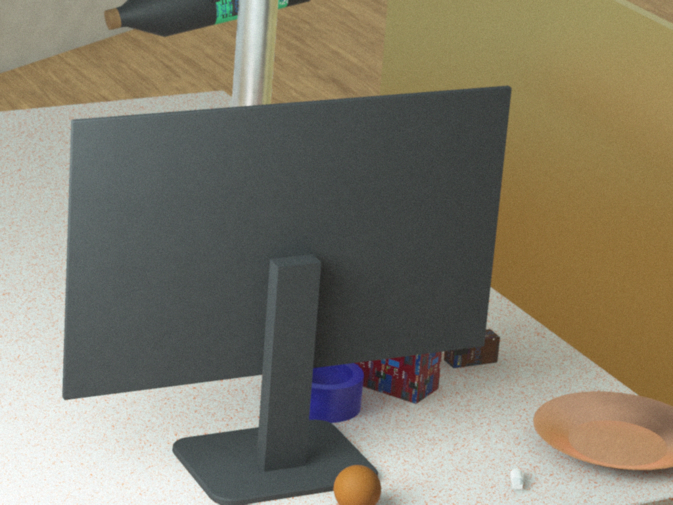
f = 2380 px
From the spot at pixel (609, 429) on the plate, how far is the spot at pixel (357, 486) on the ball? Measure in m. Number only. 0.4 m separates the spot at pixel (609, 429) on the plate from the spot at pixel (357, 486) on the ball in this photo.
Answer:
0.4
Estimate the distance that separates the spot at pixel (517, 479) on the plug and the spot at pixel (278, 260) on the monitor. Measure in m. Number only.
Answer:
0.4
